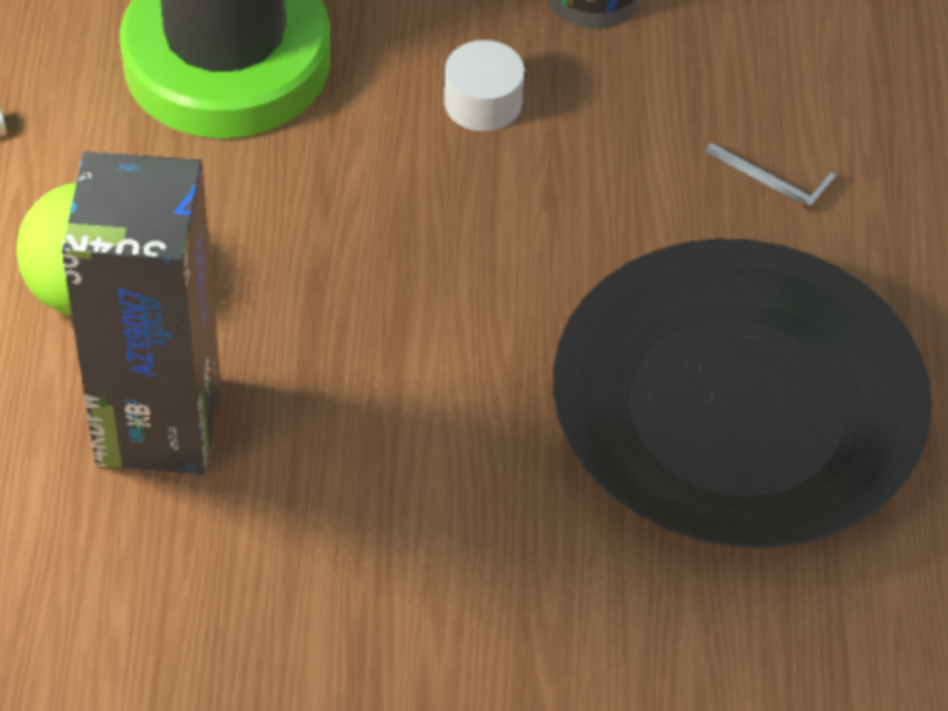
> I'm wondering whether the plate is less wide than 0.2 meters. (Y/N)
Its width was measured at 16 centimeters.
Y
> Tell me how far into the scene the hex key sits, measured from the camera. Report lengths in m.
It's 1.22 meters away.
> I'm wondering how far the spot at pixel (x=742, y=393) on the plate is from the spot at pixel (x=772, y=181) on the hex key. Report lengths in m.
I get 0.12 meters.
